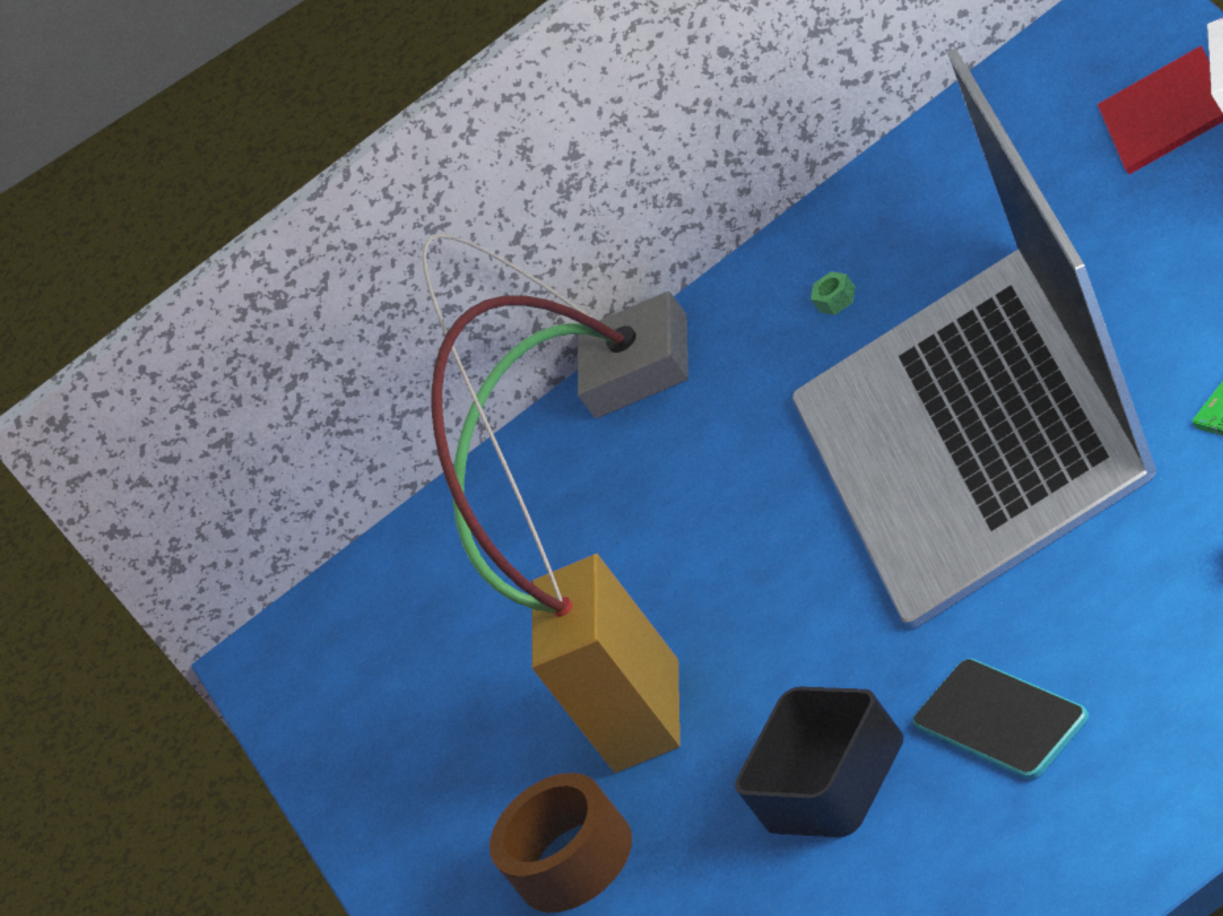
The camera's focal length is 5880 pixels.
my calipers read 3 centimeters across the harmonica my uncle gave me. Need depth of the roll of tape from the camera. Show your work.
Actual span: about 10.0 cm
Opposite edges: (511, 882), (610, 802)
Span in pixels = sqrt((610 - 511)^2 + (882 - 802)^2) = 127 px
Depth = focal length * actual span / span in pixels = 5880 * 10.0 / 127 = 463.0 cm
